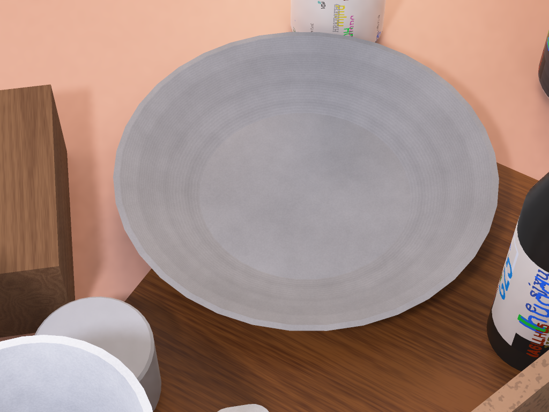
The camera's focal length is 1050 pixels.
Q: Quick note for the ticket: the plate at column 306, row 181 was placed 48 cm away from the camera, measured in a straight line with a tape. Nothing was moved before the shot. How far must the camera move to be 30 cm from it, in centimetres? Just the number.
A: 18
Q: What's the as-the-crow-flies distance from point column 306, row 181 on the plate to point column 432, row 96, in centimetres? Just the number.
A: 7.2
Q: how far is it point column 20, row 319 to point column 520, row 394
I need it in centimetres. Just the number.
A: 20.2
